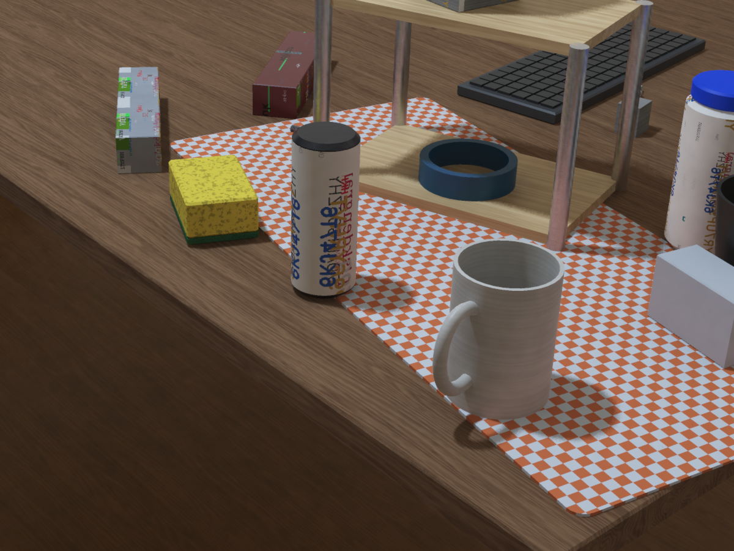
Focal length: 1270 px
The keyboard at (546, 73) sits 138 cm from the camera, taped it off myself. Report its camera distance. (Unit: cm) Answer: 138
